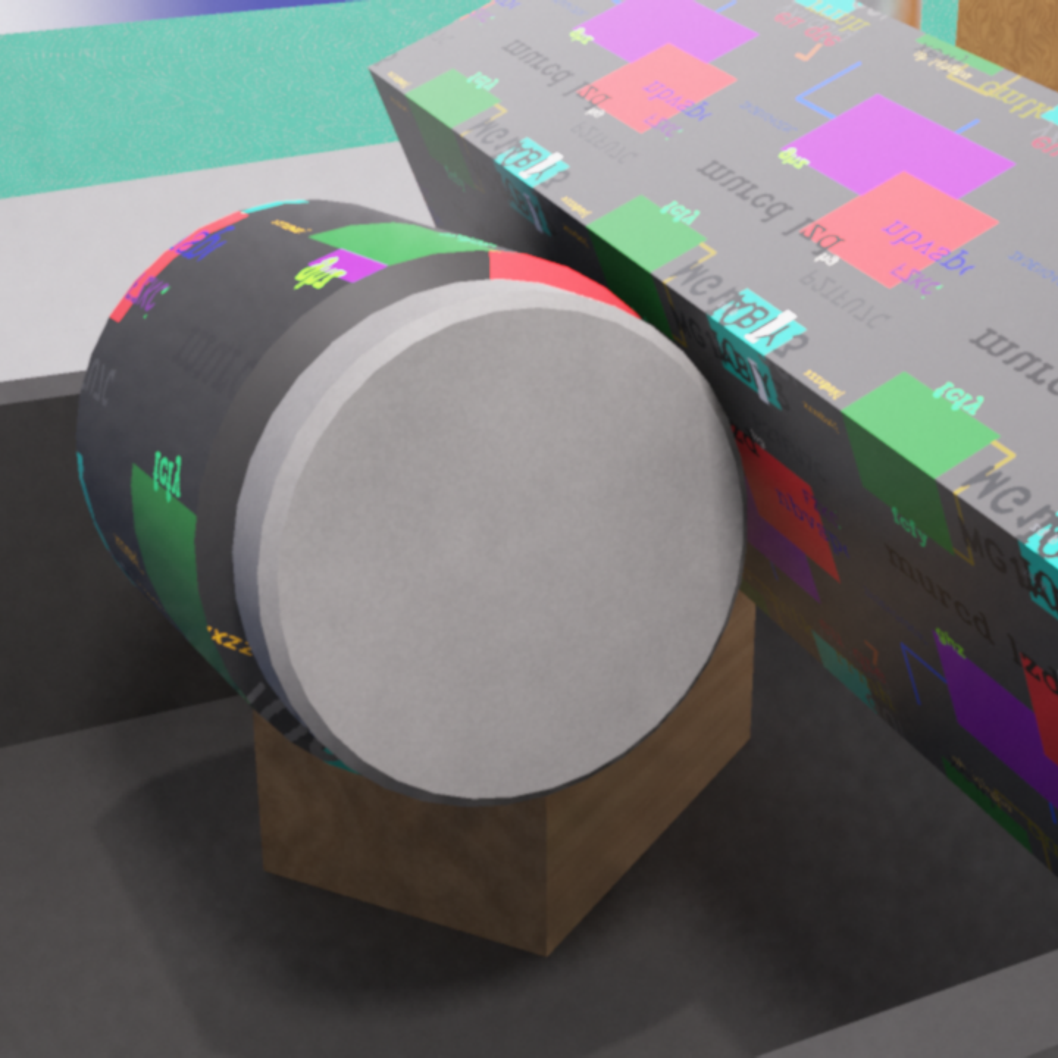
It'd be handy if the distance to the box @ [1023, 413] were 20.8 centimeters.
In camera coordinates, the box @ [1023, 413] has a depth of 24.4 centimeters.
